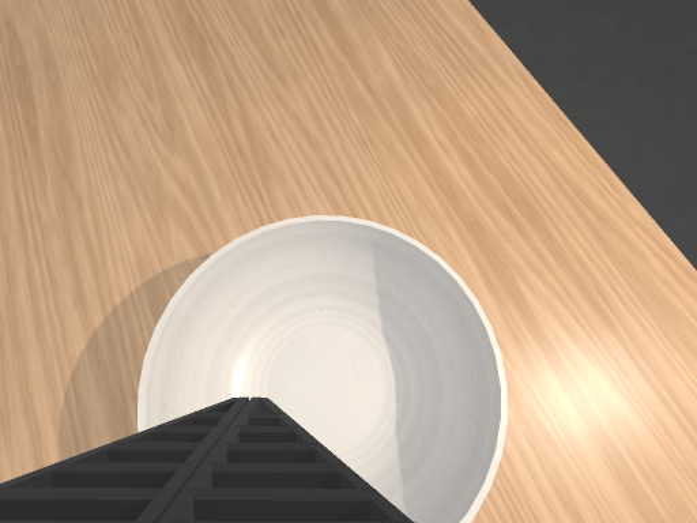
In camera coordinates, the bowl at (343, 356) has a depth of 23 cm.
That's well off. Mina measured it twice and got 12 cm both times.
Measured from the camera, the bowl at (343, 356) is 12 cm away.
